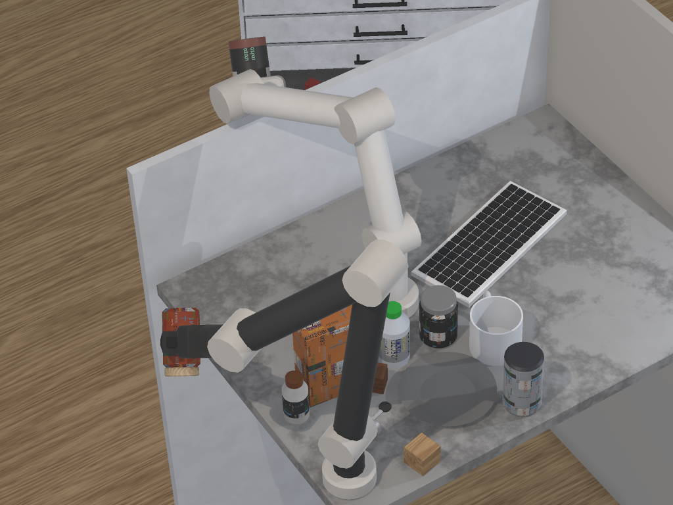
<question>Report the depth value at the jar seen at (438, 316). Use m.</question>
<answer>3.48</answer>
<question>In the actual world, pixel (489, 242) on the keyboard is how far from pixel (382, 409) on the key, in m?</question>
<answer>0.43</answer>
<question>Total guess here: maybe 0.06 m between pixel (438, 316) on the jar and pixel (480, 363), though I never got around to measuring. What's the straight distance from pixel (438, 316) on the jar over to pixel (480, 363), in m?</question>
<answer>0.11</answer>
